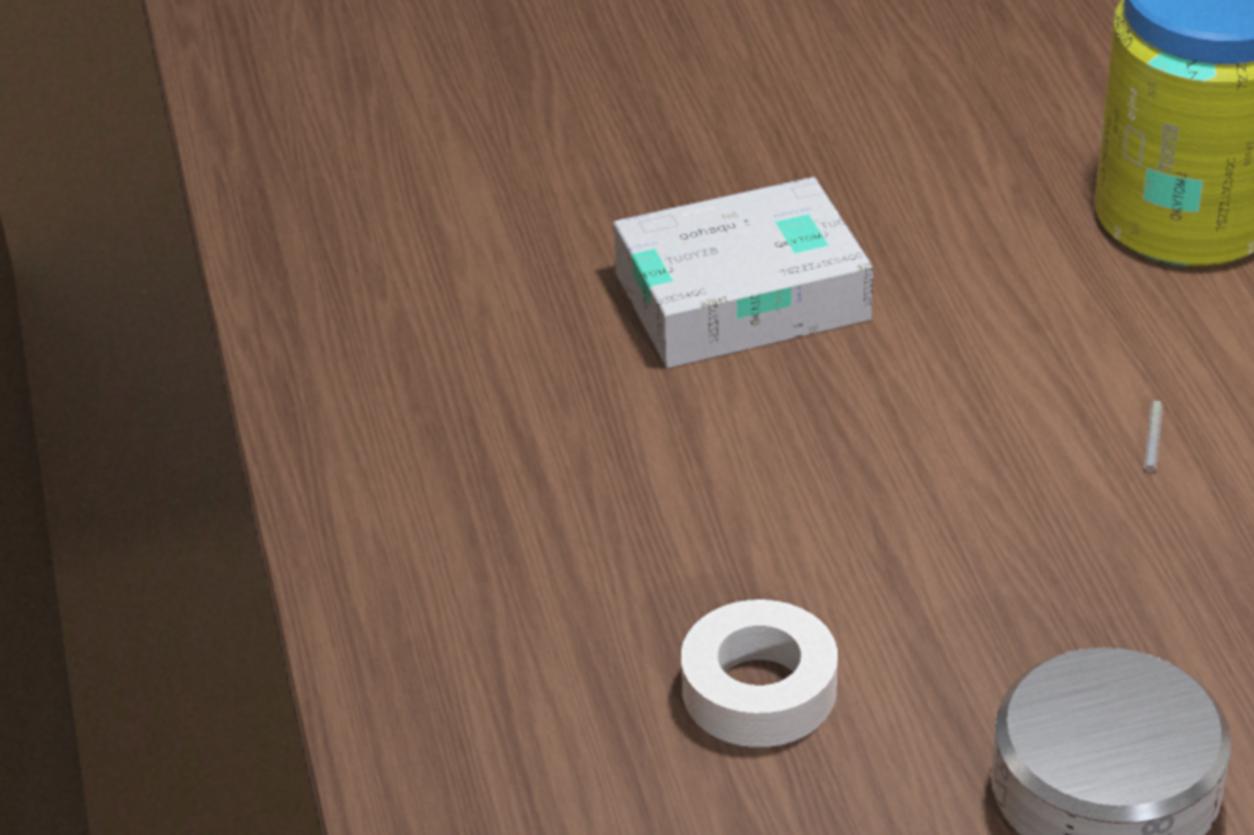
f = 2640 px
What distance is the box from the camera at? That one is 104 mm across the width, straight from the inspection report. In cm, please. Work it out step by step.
True span = 10.4 cm (your figure)
Endpoints: (630, 297), (855, 243)
Apparent span = sqrt((855 - 630)^2 + (297 - 243)^2) = 231 px
Depth = focal length * true span / apparent span = 2640 * 10.4 / 231 = 118.9 cm
